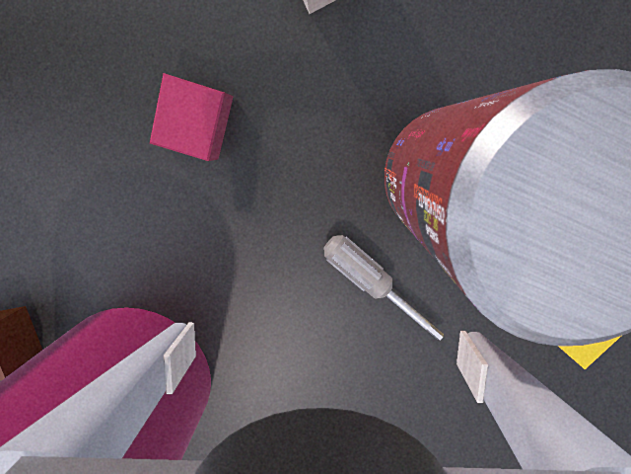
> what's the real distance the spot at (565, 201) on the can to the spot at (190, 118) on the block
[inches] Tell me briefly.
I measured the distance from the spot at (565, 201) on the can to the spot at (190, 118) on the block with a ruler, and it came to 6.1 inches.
It's 6.1 inches.
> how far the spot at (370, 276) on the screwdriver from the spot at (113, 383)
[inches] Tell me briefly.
It comes to 4.9 inches.
